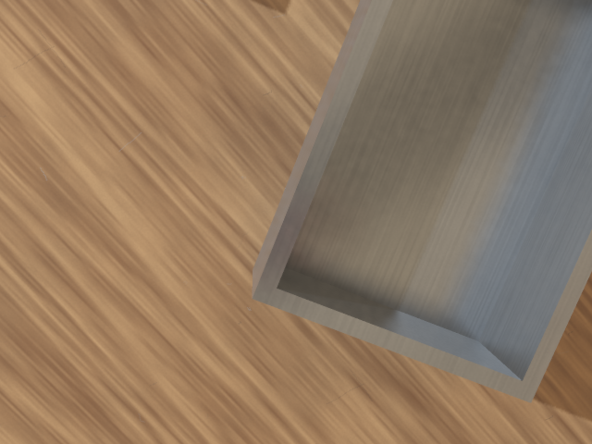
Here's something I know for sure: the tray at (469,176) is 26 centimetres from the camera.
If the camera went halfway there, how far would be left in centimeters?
13 centimetres

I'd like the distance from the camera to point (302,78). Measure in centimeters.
Around 25.3 centimetres

